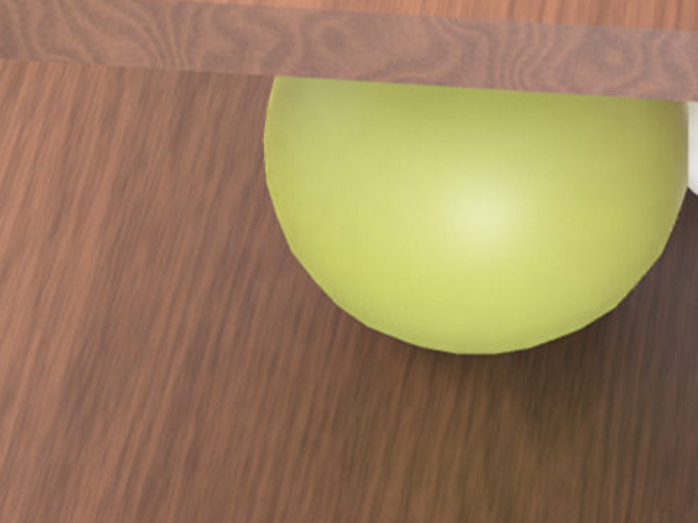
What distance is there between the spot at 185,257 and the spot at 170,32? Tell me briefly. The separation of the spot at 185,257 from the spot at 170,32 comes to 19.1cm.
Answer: It's 19.1cm.
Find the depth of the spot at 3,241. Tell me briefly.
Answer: The camera is 92.2cm from the spot at 3,241.
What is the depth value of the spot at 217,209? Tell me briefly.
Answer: The depth is 92.7cm.
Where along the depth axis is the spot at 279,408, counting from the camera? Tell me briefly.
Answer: The camera is 88cm from the spot at 279,408.
